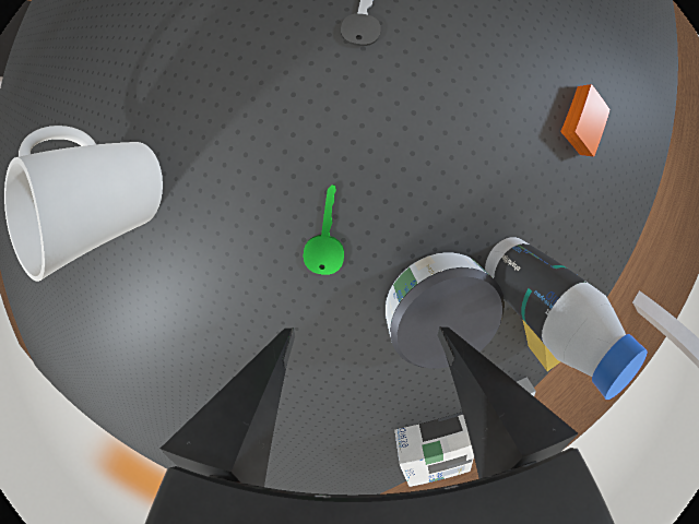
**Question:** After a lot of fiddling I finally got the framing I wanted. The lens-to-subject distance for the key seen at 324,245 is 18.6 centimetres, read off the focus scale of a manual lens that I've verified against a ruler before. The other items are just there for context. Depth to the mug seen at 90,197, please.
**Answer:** That's 9.4 centimetres.

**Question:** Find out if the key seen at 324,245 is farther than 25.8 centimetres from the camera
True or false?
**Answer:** false

